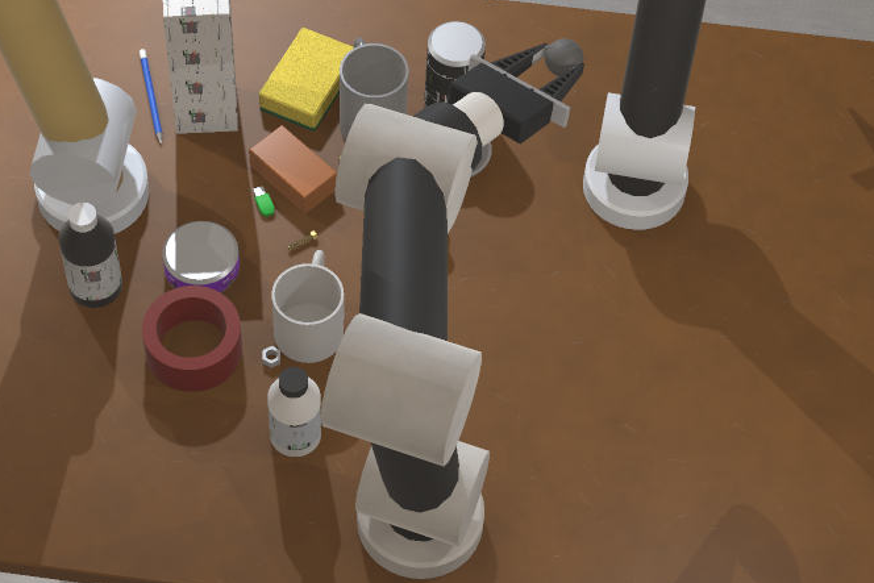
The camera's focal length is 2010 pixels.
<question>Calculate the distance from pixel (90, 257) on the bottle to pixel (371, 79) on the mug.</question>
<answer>Just about 42 centimeters.</answer>
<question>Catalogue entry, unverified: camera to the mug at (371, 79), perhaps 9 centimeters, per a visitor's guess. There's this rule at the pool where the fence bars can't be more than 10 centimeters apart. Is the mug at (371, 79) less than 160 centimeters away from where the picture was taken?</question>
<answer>Nope.</answer>
